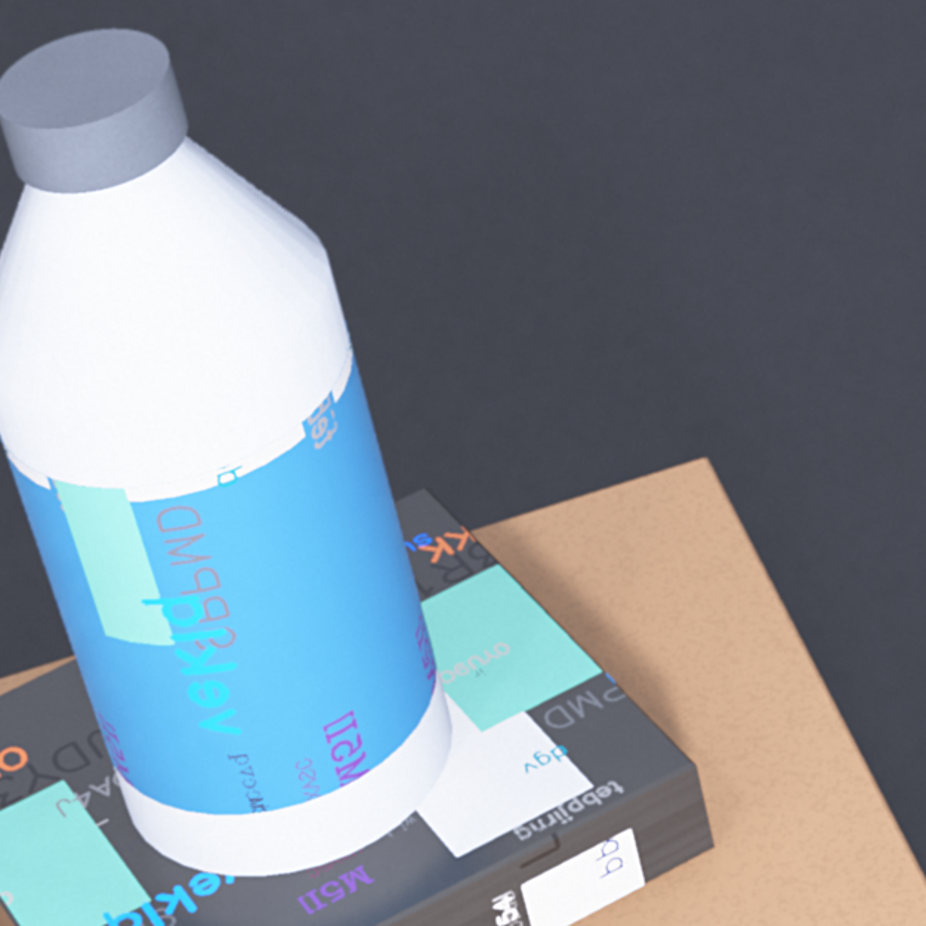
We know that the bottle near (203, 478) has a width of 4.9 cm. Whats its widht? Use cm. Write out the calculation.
Real size ≈ 4.9 cm (from the question)
Answer: 4.9 cm
